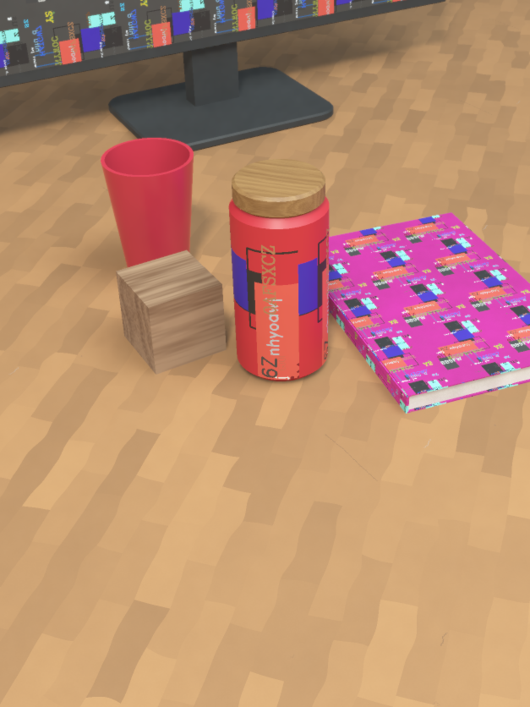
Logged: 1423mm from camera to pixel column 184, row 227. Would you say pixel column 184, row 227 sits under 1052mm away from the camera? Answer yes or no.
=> no
